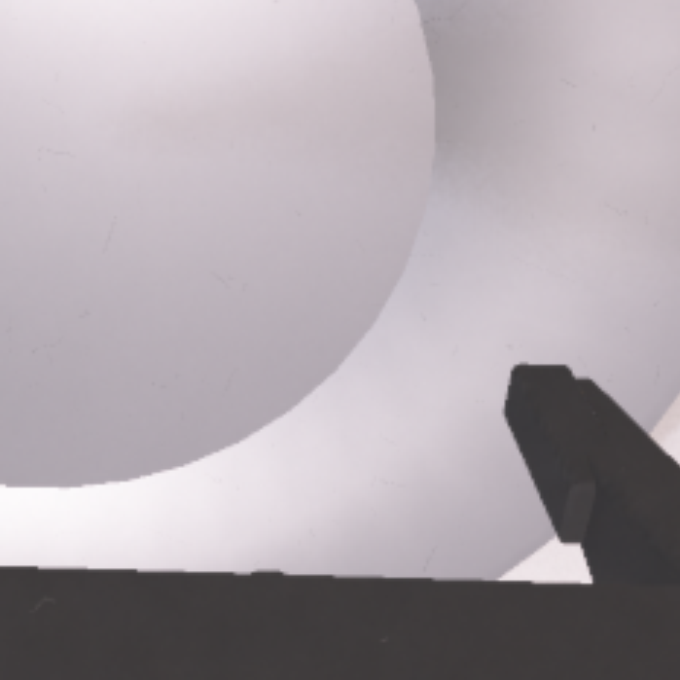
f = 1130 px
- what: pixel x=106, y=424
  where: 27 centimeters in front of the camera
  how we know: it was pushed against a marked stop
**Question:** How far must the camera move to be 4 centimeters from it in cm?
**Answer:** Going by the figure you gave, it's 23 centimeters.

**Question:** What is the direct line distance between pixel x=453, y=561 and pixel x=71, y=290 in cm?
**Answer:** It comes to 11.5 centimeters.

